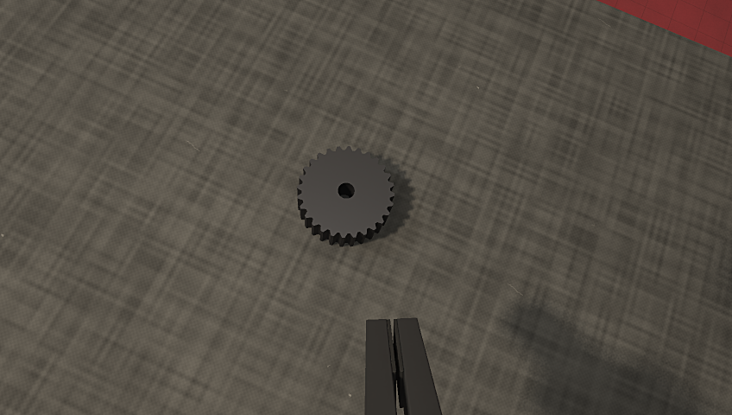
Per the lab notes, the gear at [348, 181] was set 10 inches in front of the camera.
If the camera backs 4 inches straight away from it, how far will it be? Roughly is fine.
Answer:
14 inches
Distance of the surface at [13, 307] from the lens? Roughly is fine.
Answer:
9 inches
